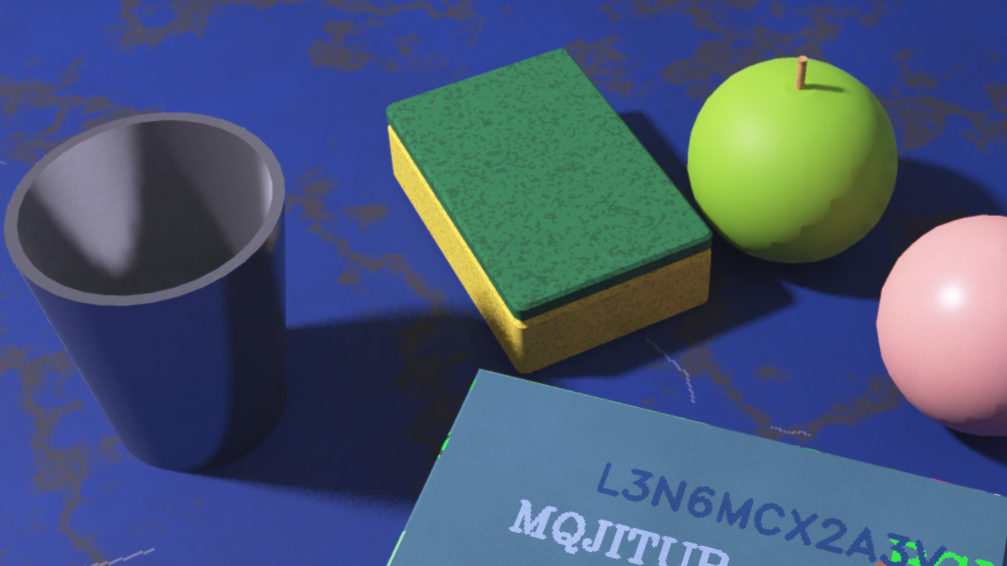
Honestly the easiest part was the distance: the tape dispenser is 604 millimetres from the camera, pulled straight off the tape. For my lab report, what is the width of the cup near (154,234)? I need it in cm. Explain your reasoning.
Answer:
Depth ≈ 38.5 cm
Edges: (67, 350), (284, 220)
Size in the image = √((284 - 67)² + (350 - 220)²) = 253 px
Focal length ≈ 1630 px
Real size = depth × size in the image / focal length = 38.5 × 253 / 1630 = 6.0 cm
